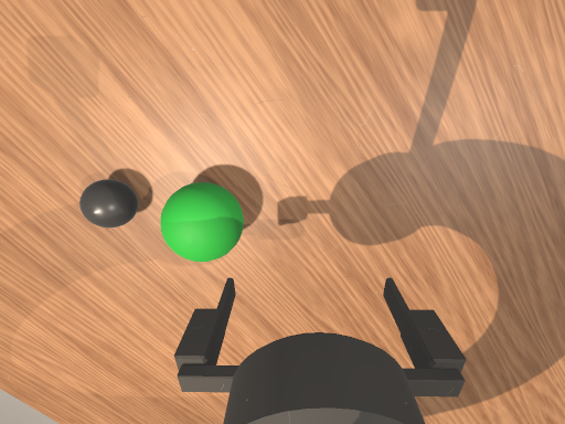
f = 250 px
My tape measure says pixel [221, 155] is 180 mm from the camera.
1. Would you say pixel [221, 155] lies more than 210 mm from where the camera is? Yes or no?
no
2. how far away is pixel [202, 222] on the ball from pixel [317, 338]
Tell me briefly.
95 mm
